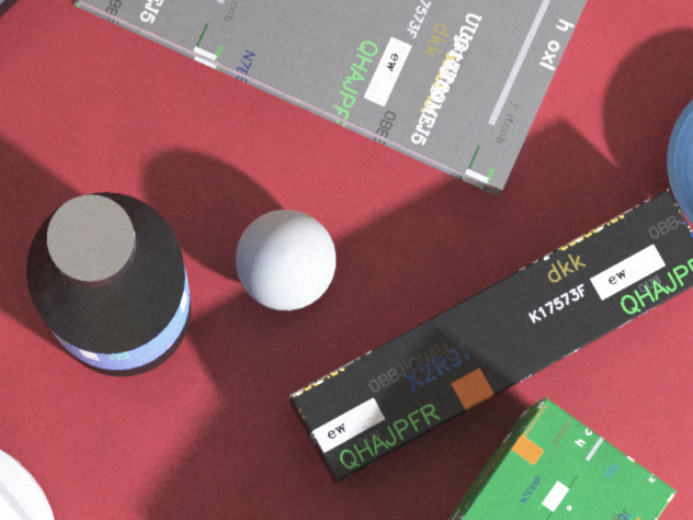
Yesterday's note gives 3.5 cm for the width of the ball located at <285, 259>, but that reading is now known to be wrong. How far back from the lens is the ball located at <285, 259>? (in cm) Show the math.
Actual size ≈ 4.2 cm
Opposite edges: (236, 260), (334, 260)
Size in pixels = 334 − 236 = 98 px
Focal length ≈ 2530 px
Distance = focal length × actual size / size in pixels = 2530 × 4.2 / 98 = 108.4 cm
